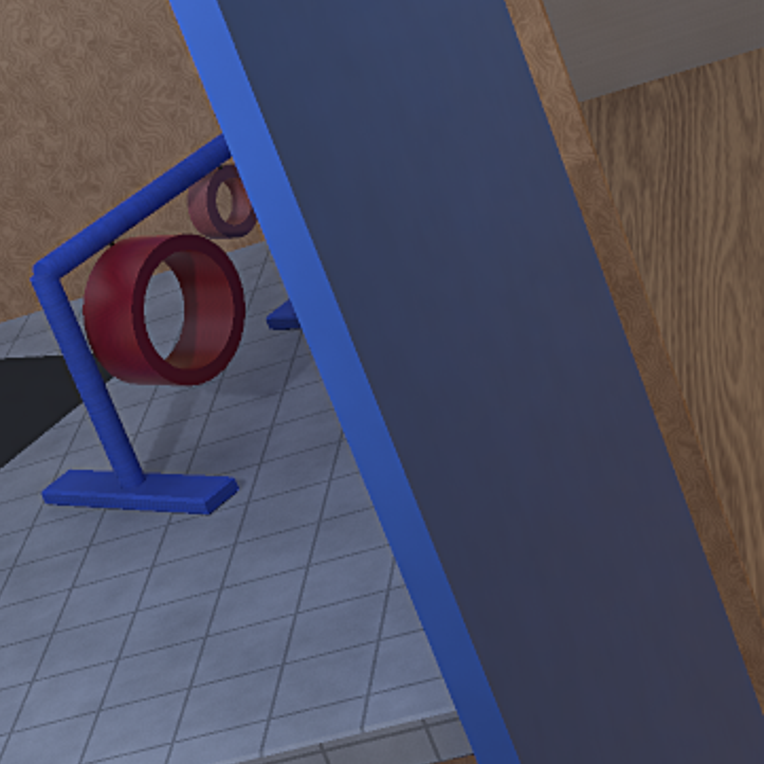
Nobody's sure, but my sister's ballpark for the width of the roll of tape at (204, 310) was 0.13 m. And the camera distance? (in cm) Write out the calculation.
Real size ~ 10.7 cm
Opposite edges: (83, 308), (244, 308)
Apparent size = 244 - 83 = 161 px
Focal length ~ 2530 px
Depth = focal length * real size / apparent size = 2530 * 10.7 / 161 = 168.1 cm
